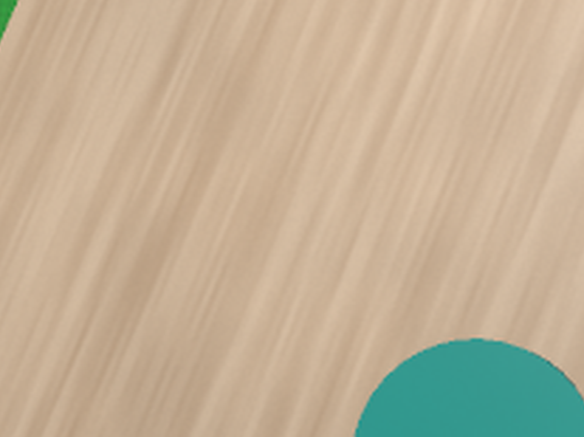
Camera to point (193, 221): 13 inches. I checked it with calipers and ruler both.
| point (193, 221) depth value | 13 inches |
